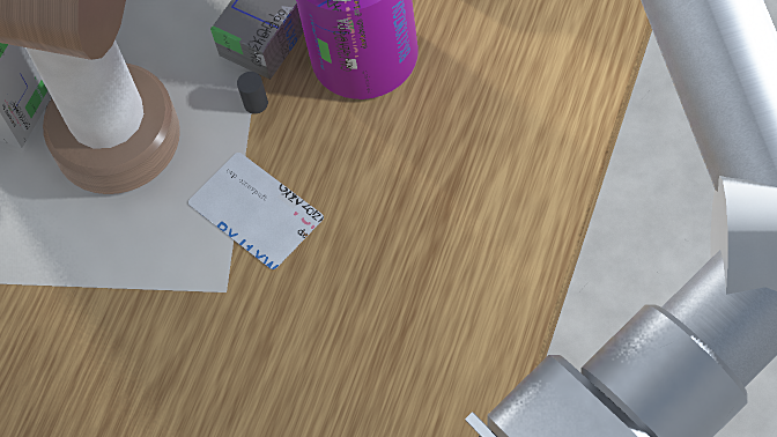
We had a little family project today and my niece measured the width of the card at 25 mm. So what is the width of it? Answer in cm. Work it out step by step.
True size = 2.5 cm (your figure)
Answer: 2.5 cm
